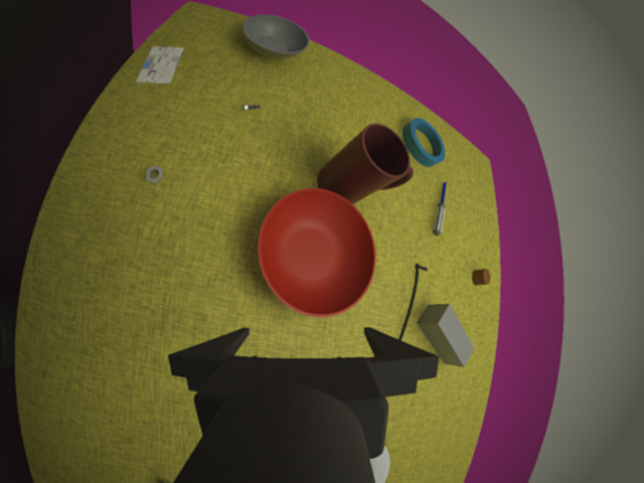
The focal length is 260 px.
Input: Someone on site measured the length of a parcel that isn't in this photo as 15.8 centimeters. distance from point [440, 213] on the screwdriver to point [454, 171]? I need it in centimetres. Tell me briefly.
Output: approx 15.8 centimeters
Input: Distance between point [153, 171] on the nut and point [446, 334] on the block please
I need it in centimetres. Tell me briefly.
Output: Close to 45.4 centimeters.
